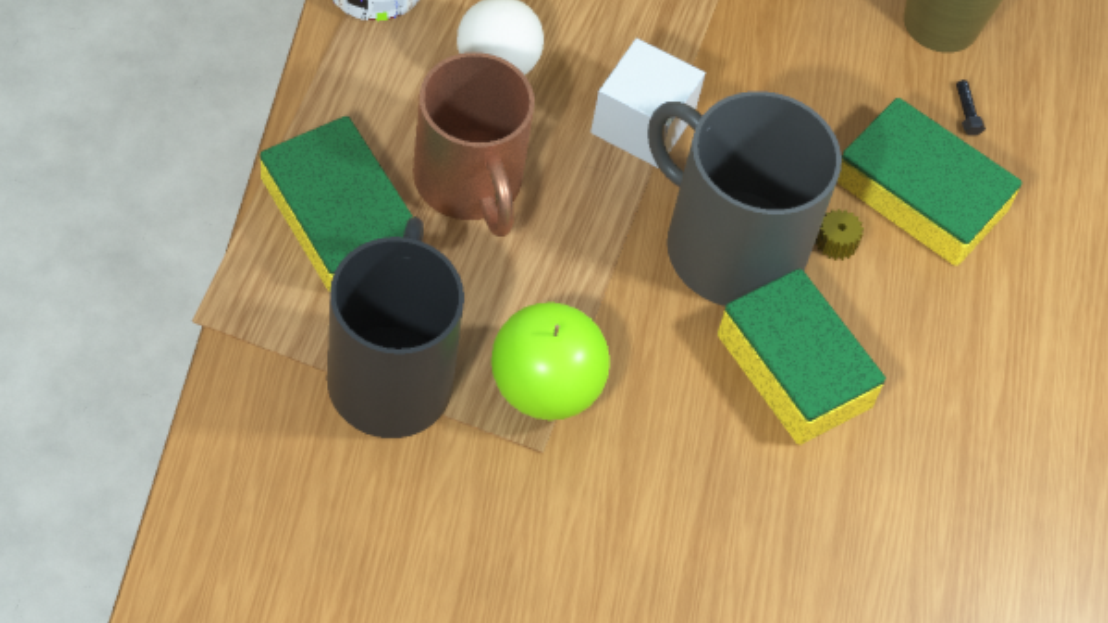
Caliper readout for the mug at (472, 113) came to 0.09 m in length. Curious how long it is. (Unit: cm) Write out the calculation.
Real size ≈ 9.0 cm (your figure)
No estimate is needed, so the answer is 9.0 cm.
